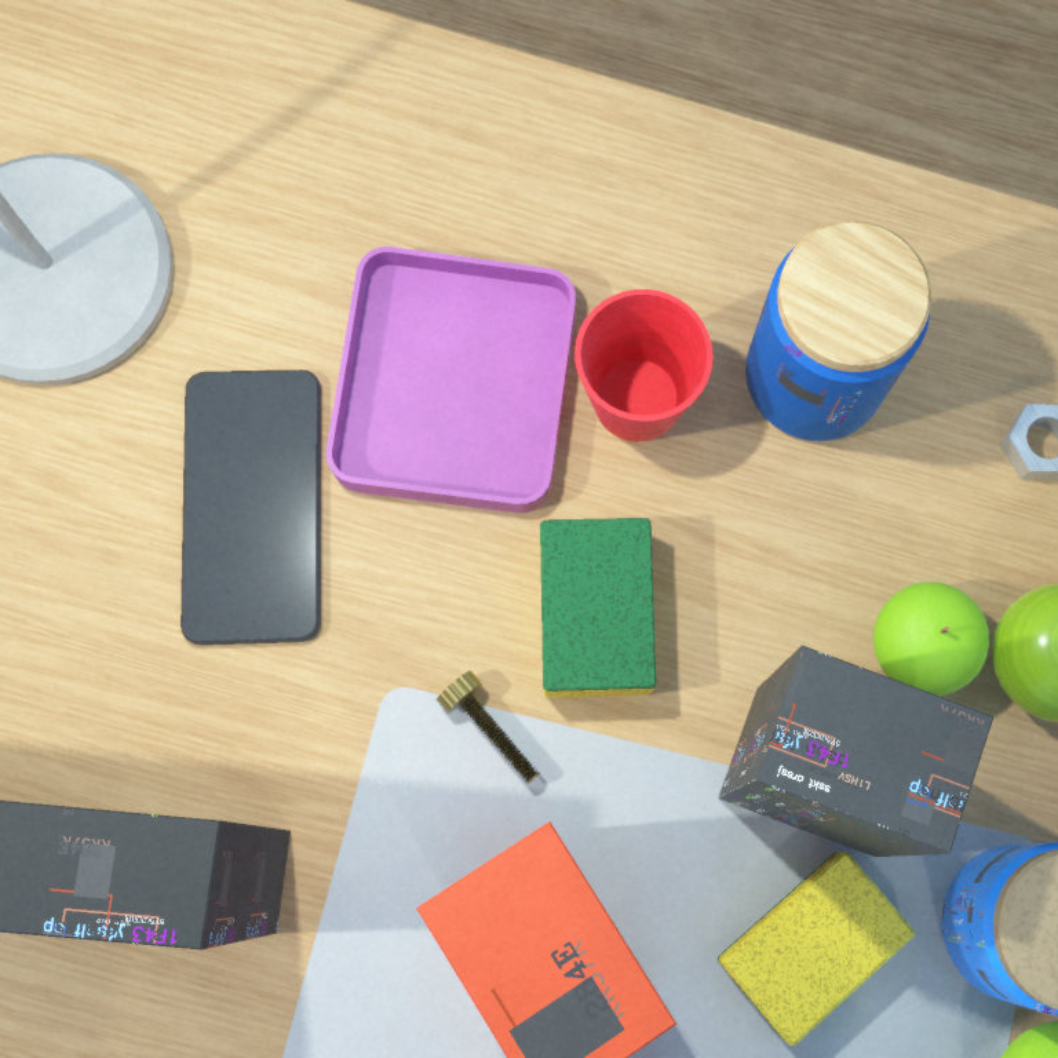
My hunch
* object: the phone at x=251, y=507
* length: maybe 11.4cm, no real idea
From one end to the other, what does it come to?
15cm
